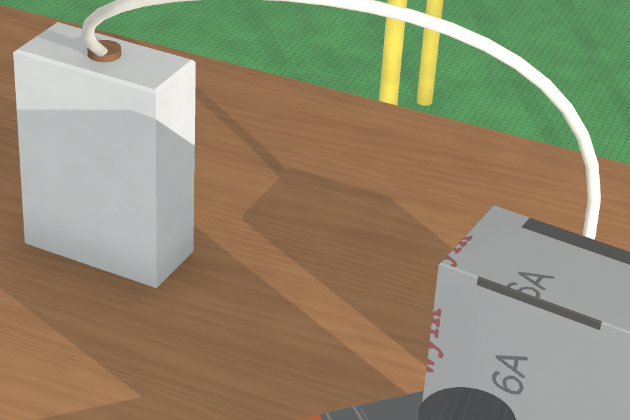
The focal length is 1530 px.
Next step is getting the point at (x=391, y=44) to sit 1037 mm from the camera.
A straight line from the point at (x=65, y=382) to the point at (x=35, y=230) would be 148 mm long.
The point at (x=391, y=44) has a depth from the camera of 2216 mm.
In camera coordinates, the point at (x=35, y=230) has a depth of 1056 mm.
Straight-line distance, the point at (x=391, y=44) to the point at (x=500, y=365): 1541 mm.
